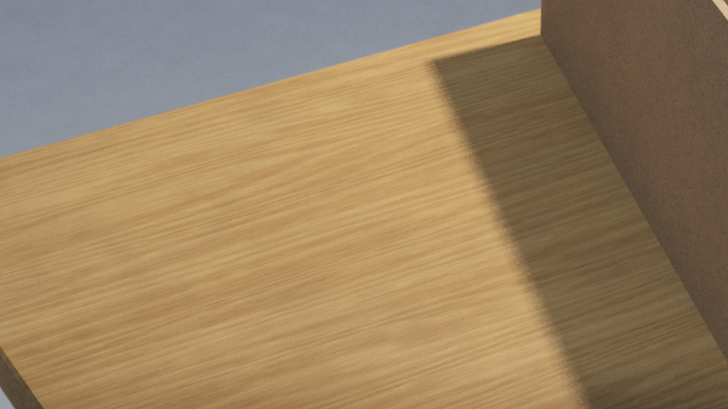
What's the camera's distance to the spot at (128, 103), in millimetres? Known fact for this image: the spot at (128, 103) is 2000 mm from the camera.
2000 mm
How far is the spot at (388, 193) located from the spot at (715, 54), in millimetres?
Approximately 190 mm
